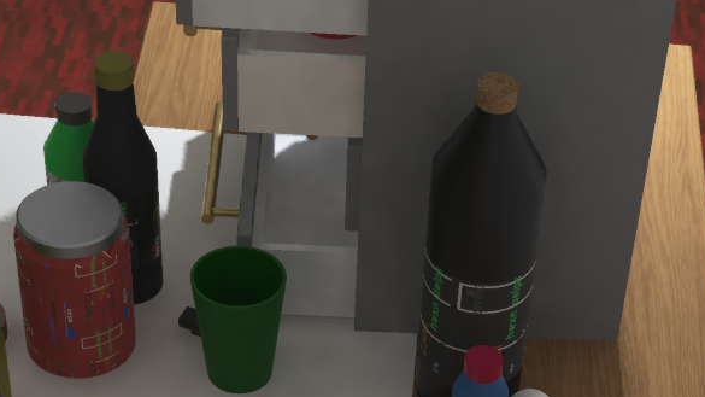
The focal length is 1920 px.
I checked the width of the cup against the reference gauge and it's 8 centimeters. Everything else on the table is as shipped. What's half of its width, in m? 0.04 m
